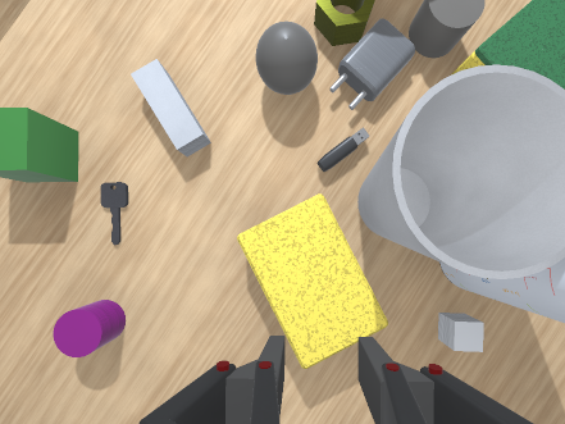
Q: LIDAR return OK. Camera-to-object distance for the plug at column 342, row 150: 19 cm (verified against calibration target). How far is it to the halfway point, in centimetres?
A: Going by the figure you gave, it's 9.5 cm.
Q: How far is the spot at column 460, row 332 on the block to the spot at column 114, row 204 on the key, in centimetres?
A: Straight line: 26.3 cm.
